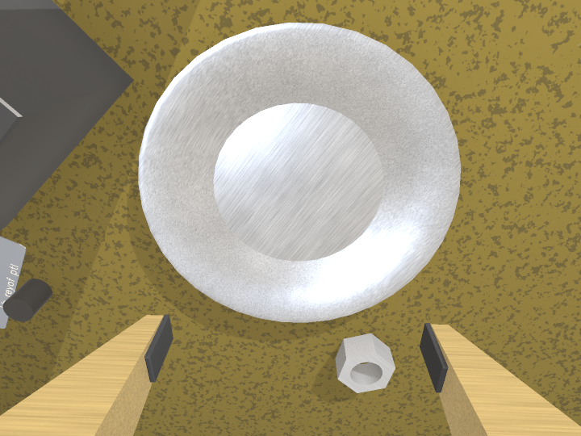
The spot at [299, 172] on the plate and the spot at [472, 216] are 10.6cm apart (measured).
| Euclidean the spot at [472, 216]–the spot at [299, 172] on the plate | 10.6cm |
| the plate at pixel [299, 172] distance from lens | 20.9cm |
